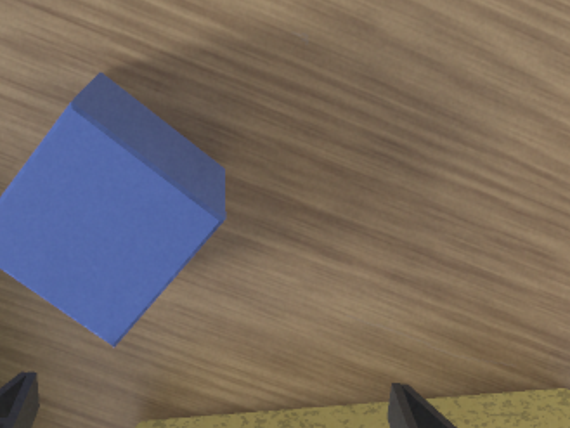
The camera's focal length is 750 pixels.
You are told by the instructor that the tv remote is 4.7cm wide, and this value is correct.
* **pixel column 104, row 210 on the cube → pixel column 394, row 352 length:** 8.7cm
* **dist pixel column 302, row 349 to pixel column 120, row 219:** 6.9cm
